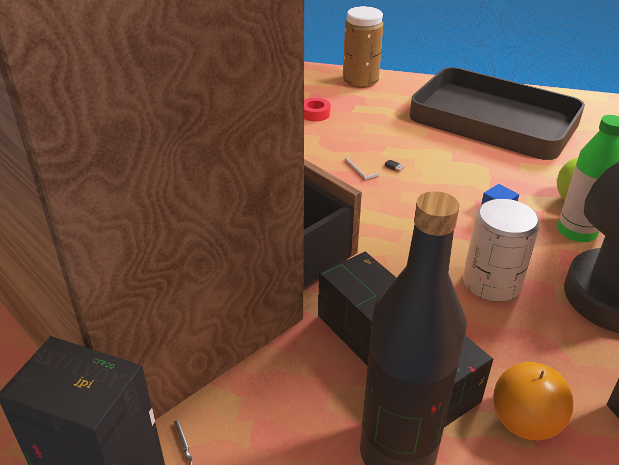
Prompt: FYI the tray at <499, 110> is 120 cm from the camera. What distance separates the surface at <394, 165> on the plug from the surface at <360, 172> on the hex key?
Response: The direct distance between the surface at <394, 165> on the plug and the surface at <360, 172> on the hex key works out to 5.8 cm.

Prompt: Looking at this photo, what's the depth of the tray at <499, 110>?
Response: Seen from the camera, the tray at <499, 110> lies at a depth of 120 cm.

